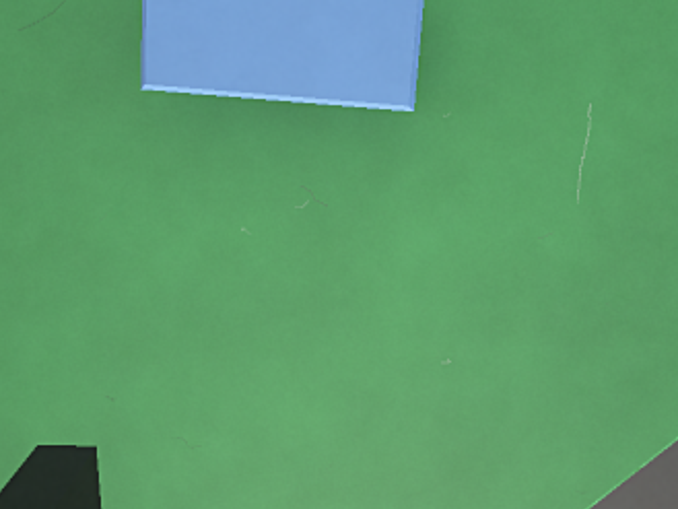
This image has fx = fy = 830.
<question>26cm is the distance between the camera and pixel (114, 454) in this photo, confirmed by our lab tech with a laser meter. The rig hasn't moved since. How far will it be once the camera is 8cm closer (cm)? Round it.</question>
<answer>18cm</answer>
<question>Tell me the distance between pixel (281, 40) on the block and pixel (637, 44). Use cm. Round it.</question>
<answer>9cm</answer>
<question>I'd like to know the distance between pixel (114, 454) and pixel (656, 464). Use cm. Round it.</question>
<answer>86cm</answer>
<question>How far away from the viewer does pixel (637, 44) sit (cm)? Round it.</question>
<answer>21cm</answer>
